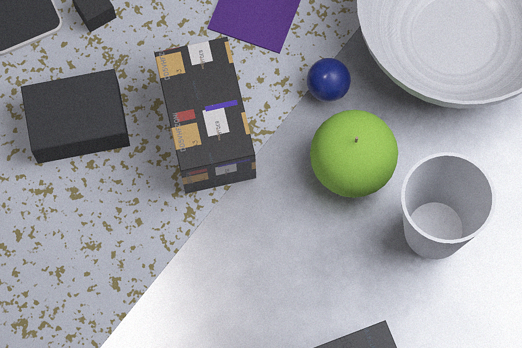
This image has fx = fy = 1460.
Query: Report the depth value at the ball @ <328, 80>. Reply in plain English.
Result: It's about 4.3 ft away.
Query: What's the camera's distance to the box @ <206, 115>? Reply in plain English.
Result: Roughly 4.2 ft.
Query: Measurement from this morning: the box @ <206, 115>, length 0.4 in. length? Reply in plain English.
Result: That 0.4 in doesn't fit this picture. I'd estimate 0.4 ft.
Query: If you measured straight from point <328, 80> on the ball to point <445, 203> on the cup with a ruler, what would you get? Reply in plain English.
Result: I get 0.5 ft.
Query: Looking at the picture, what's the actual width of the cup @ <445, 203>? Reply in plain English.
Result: Close to 0.3 ft.
